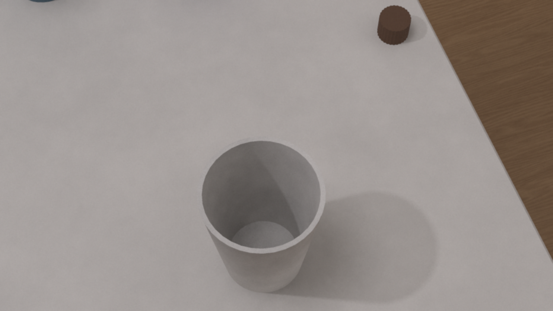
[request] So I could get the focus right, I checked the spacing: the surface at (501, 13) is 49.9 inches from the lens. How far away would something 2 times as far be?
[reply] 99.8 inches
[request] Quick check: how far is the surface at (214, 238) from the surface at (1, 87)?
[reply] 7.8 inches
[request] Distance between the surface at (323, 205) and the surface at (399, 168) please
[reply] 4.3 inches
